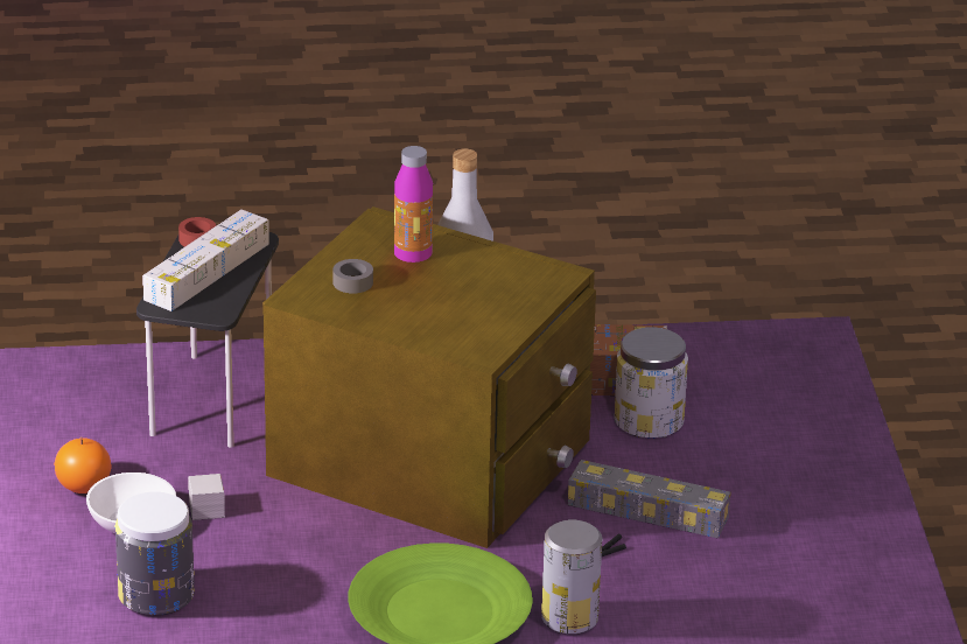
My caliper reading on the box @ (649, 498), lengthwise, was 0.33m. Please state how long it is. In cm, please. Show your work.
True size ≈ 33.0 cm, as given
So the length is 33.0 cm.
